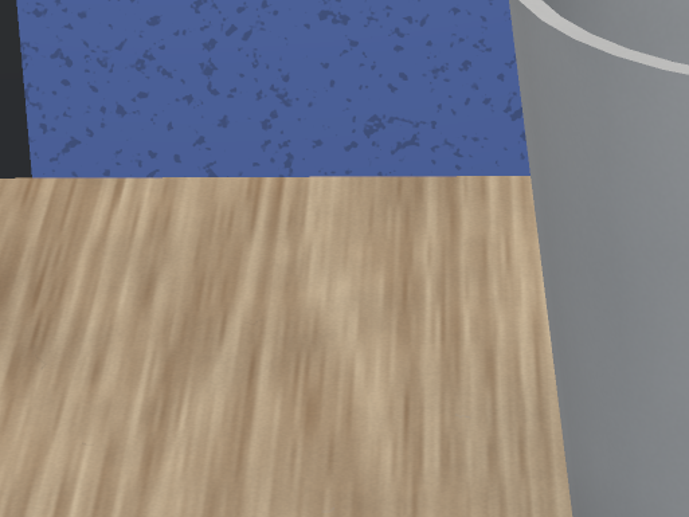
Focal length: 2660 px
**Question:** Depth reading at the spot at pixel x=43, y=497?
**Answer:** About 46.6 cm.

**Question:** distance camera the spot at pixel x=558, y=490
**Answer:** About 46.3 cm.

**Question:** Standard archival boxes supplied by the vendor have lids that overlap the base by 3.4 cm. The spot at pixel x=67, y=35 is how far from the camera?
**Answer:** It's roughly 95.4 cm from the lens.

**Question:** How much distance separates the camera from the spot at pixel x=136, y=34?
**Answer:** 95.3 cm or so.

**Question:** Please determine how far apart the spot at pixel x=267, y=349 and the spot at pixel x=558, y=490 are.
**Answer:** Around 7.4 cm, point to point.

